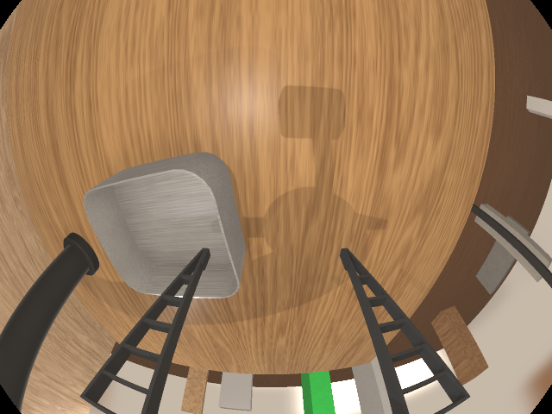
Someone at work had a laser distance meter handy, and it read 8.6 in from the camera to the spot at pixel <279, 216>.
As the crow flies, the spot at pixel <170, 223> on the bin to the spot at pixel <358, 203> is 8.5 in.
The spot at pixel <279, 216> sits 8.6 in from the camera.
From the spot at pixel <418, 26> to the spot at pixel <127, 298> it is 24.2 in.
